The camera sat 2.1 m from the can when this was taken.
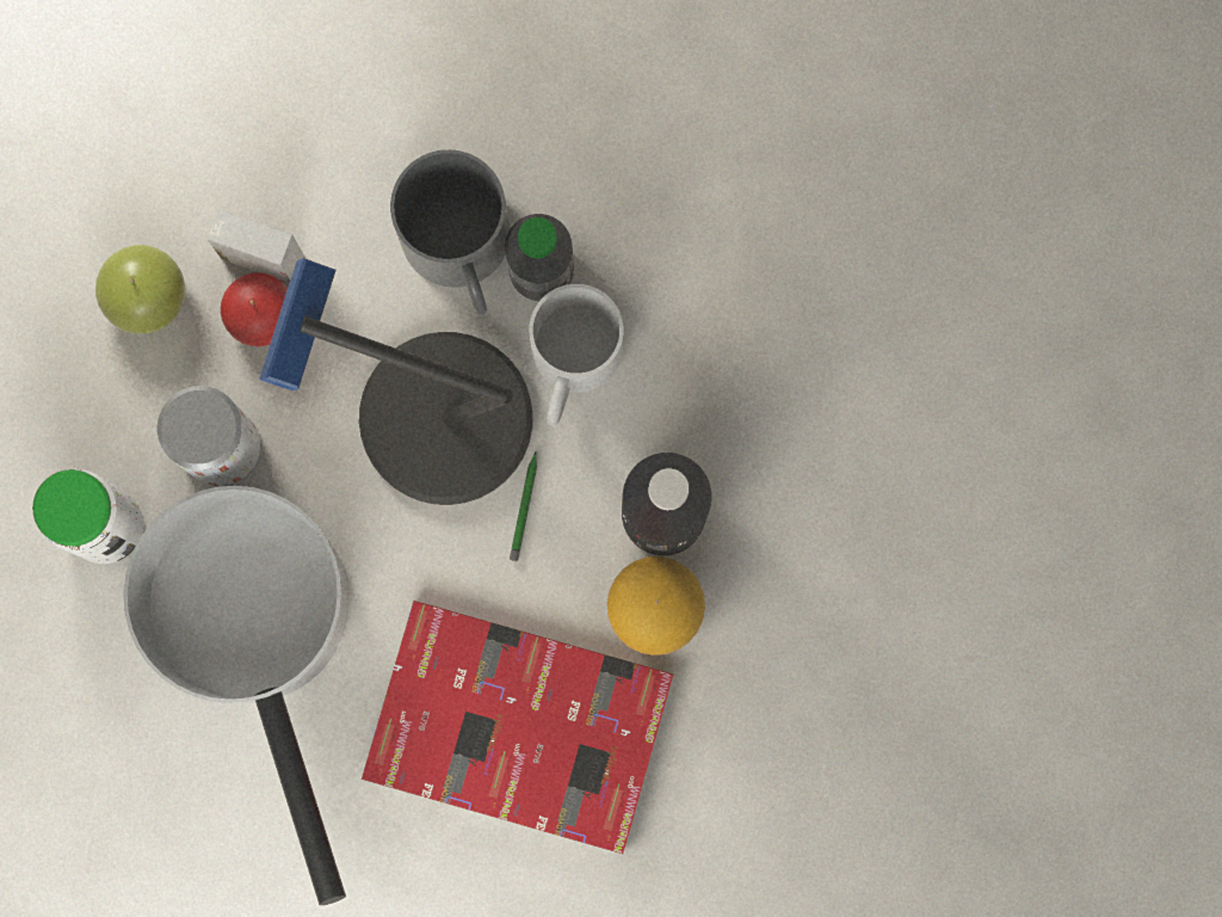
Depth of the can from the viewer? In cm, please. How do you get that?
Distance ~ 210.0 cm (your figure)
So the depth is 210.0 cm.
